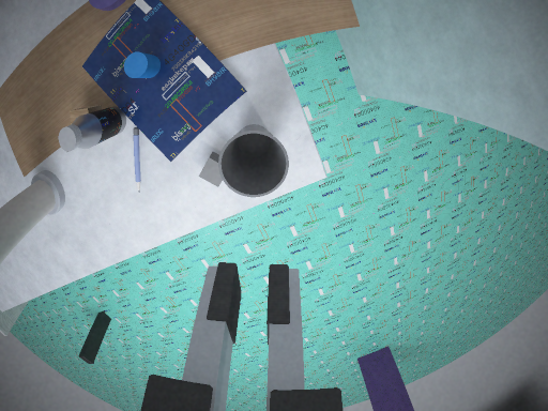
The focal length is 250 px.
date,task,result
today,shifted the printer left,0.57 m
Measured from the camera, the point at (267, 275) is 1.35 m away.
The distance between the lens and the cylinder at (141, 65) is 0.24 m.
